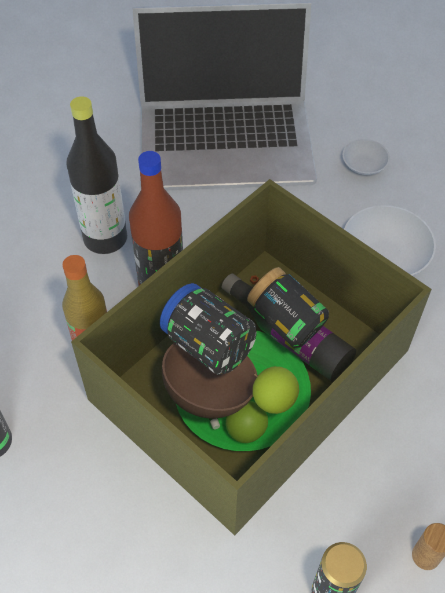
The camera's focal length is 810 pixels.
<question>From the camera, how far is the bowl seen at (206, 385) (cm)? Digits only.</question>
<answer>116.1</answer>
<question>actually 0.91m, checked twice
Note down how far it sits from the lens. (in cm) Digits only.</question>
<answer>91</answer>
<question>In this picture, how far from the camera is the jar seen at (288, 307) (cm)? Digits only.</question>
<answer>88.1</answer>
